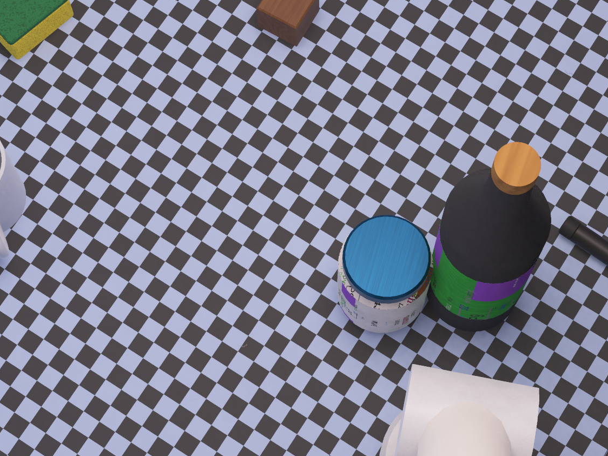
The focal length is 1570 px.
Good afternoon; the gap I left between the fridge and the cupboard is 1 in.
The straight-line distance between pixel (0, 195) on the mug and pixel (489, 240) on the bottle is 16 in.
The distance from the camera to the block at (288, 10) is 52 in.
